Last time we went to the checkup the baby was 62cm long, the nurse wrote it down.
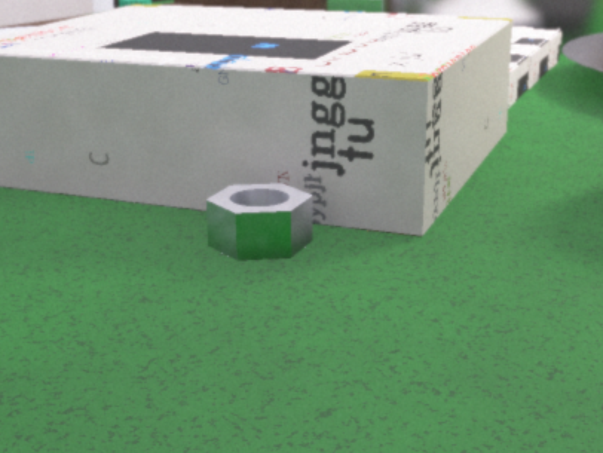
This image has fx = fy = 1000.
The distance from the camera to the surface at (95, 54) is 39cm.
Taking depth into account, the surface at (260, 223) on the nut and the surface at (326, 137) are 5cm apart.
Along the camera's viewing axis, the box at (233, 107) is 37cm out.
